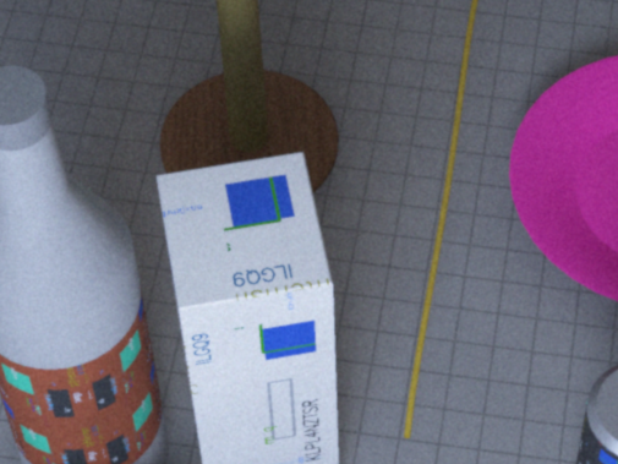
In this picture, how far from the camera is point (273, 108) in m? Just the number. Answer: 1.159
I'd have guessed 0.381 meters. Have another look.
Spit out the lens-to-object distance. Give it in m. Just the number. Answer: 1.159
